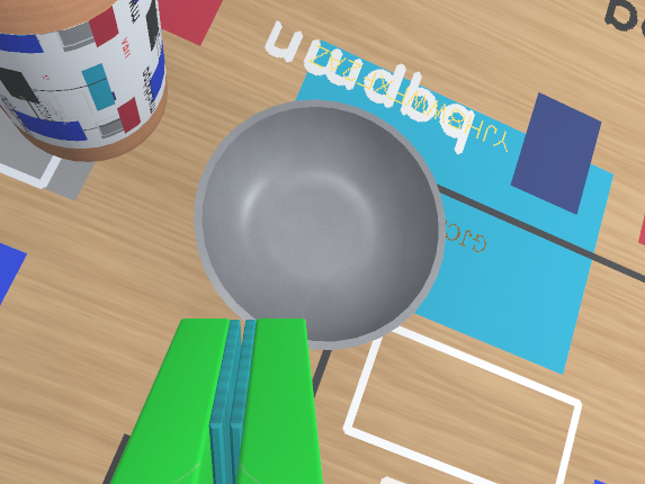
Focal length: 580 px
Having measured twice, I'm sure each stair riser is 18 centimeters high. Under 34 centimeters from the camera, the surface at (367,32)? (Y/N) Y
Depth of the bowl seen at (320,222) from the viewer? 24.1 centimeters
